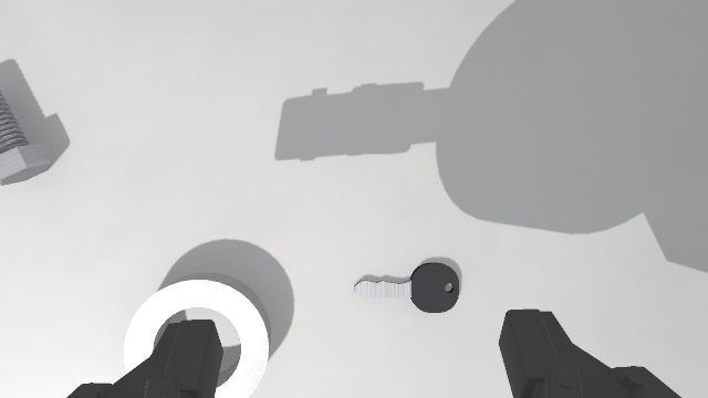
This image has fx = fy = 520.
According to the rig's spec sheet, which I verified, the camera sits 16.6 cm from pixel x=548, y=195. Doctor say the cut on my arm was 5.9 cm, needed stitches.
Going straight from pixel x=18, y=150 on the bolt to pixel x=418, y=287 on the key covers 11.7 cm.
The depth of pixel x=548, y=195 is 16.6 cm.
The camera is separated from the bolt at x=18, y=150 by 13.6 cm.
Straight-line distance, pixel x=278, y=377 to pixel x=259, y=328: 2.3 cm.
